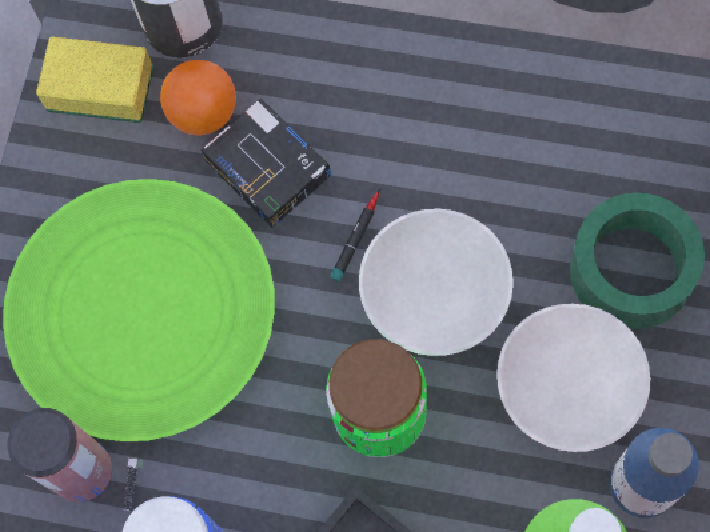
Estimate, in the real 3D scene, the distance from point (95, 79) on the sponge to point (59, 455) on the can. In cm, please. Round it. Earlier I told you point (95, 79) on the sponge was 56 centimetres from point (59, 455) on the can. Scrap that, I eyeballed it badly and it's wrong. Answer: 37 centimetres
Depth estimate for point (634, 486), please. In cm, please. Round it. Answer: 106 centimetres
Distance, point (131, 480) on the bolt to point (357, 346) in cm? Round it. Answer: 23 centimetres
